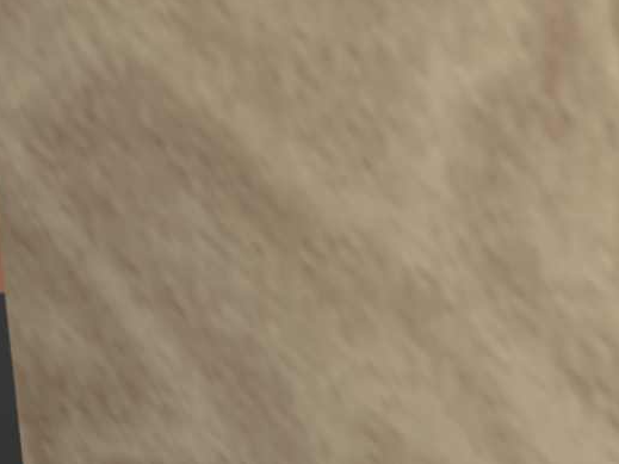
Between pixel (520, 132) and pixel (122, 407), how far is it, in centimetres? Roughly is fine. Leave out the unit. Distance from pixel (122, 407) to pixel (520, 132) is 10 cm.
10
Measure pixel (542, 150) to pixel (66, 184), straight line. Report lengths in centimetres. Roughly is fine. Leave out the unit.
8
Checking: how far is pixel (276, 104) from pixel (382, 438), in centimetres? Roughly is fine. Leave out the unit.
4
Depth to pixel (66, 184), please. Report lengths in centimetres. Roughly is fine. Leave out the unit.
46
